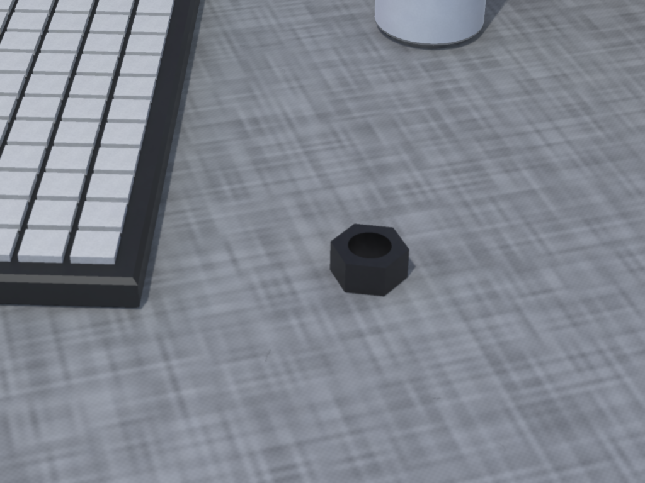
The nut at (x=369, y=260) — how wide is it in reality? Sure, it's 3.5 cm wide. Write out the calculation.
Physical size ≈ 3.5 cm (as stated)
No estimate is needed, so the answer is 3.5 cm.
